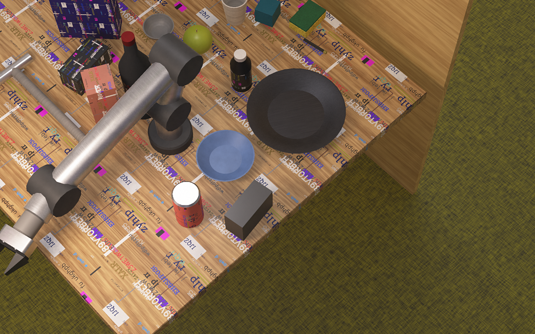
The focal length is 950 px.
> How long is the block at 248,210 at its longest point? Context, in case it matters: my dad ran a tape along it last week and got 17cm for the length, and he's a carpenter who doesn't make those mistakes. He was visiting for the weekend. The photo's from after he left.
17cm
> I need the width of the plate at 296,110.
32cm
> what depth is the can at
275cm
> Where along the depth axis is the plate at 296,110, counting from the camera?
307cm
